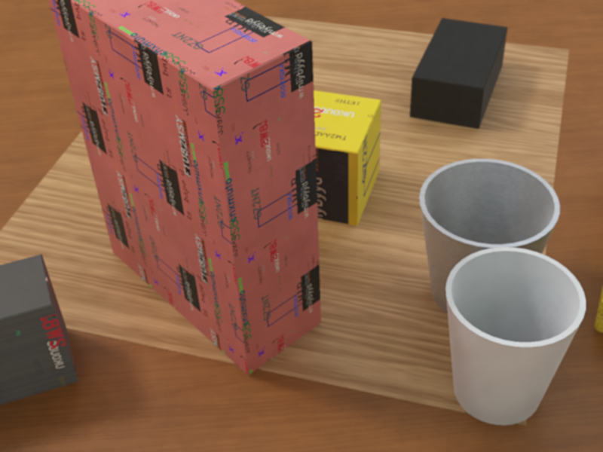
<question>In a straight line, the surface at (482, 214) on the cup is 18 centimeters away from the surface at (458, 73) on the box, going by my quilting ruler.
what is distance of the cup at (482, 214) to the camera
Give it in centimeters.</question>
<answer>58</answer>
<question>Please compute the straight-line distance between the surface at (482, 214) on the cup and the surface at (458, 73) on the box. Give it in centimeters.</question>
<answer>18</answer>
